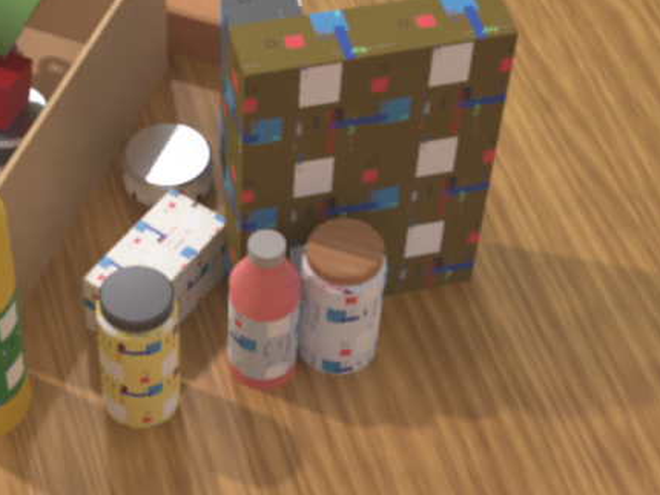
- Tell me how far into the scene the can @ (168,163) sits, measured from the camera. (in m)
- 1.6 m
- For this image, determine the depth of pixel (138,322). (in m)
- 1.34 m
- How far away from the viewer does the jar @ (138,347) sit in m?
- 1.36 m
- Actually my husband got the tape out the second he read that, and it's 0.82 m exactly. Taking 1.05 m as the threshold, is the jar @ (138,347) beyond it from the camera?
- No
